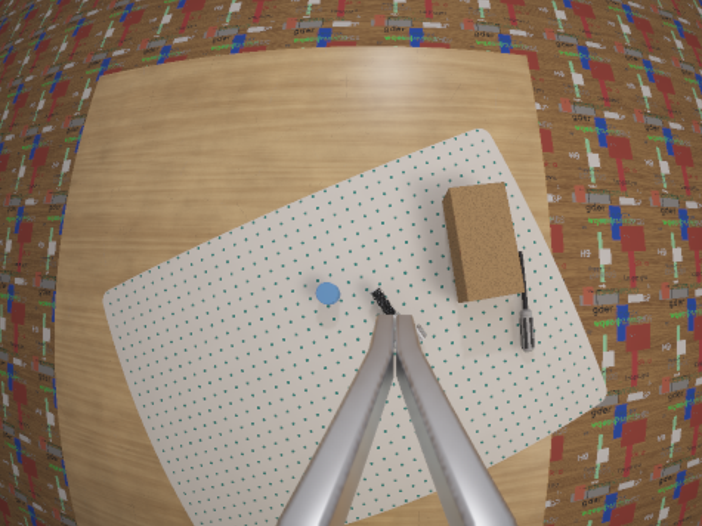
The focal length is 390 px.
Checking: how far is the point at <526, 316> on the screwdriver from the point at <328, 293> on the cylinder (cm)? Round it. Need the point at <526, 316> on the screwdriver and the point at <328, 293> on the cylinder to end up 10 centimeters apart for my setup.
Roughly 23 centimeters.
